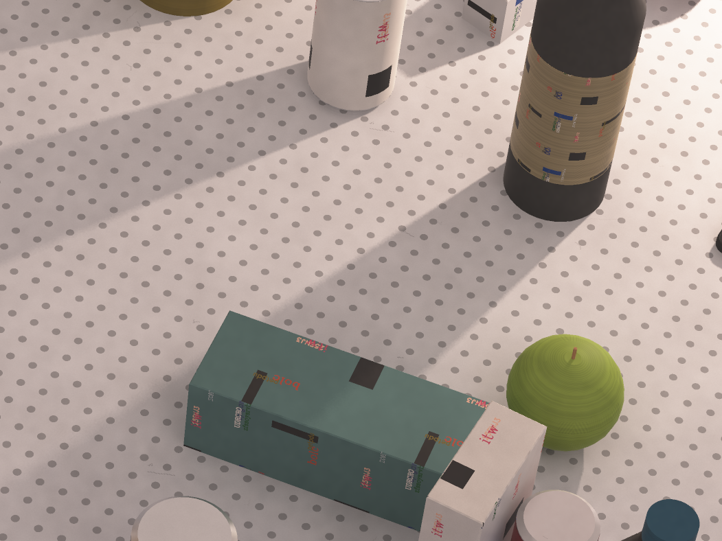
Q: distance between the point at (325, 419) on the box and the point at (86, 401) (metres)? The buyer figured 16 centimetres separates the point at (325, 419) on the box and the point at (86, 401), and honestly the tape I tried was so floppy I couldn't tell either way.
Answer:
0.18 meters
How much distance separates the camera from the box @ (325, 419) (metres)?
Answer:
2.12 meters
